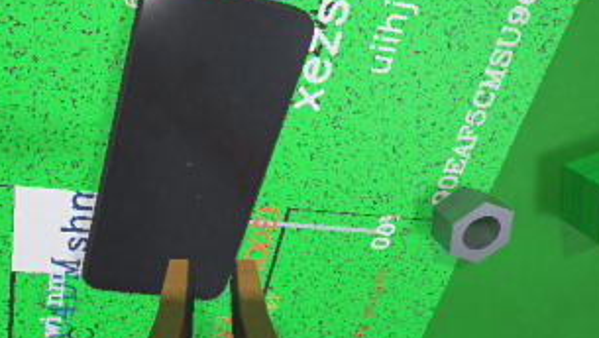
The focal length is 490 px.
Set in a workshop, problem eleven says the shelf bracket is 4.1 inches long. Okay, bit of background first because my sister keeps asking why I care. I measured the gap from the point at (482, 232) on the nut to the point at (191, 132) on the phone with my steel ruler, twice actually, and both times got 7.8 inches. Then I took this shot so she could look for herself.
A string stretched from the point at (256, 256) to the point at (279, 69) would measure 4.7 inches.
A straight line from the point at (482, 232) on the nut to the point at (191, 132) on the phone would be 7.8 inches long.
